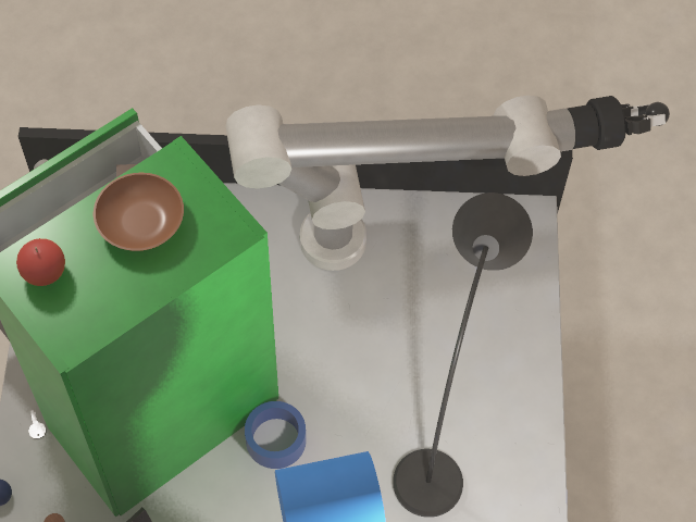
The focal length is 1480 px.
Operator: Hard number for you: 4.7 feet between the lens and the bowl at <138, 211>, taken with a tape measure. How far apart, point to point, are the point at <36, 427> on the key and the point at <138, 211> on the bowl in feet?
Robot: 1.5
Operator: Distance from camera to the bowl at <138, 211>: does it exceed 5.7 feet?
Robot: no
